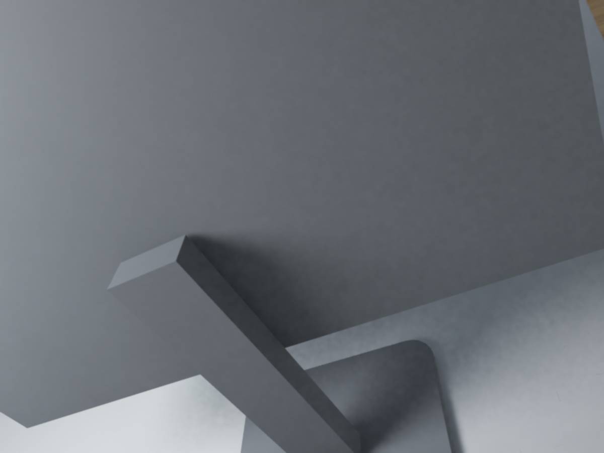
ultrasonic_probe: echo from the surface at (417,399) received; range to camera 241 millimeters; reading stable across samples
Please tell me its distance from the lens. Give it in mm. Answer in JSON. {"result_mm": 241}
